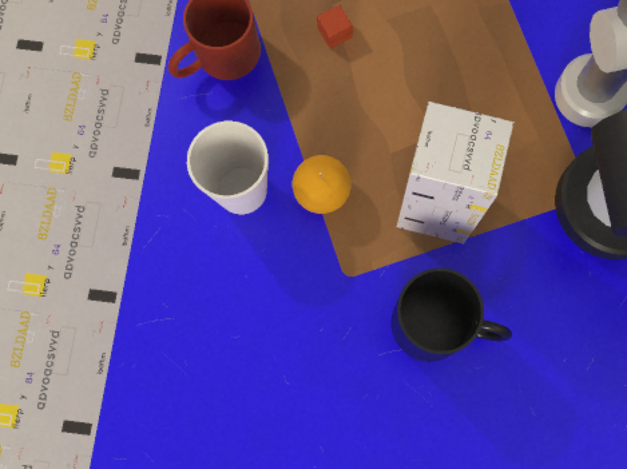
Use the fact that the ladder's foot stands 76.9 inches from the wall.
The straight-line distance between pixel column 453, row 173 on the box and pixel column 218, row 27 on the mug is 15.3 inches.
